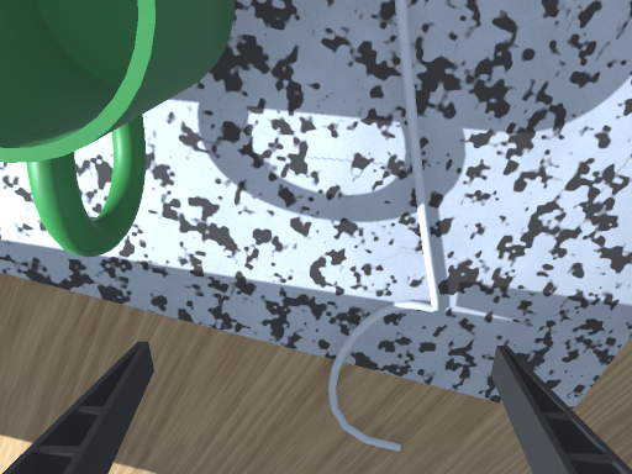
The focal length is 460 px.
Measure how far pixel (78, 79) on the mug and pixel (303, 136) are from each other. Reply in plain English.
That's roughly 8 centimetres.

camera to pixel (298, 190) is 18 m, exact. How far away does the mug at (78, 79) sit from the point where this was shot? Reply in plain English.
Approximately 15 centimetres.

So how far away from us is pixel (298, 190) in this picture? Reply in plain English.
It looks closer to 18 centimetres, so I'd double-check that 18 m.

